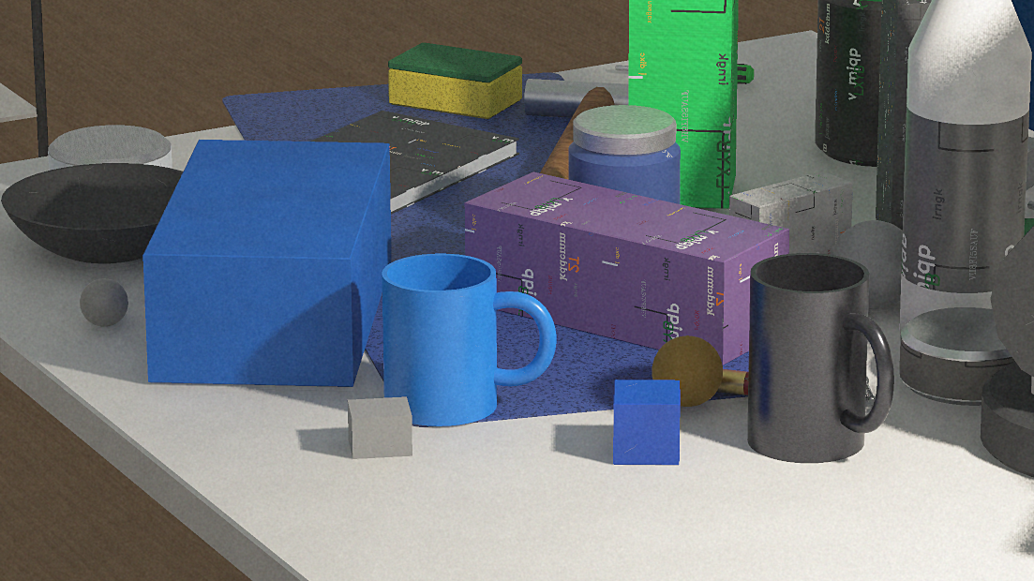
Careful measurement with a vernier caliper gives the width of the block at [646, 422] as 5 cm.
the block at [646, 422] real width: 5 cm.
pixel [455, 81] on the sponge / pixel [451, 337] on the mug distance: 80 cm.
